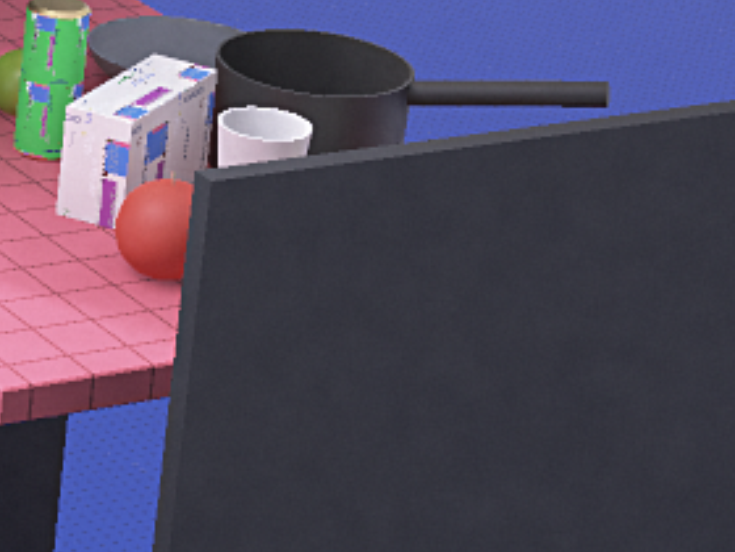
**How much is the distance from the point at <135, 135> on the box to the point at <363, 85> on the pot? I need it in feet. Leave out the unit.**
1

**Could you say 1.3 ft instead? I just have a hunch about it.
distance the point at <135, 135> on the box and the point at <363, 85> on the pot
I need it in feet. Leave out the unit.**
1

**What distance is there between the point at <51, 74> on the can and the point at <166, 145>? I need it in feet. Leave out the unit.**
0.4

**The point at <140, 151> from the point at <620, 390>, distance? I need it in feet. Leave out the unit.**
1.7

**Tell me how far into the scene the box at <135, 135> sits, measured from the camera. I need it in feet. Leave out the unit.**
10.3

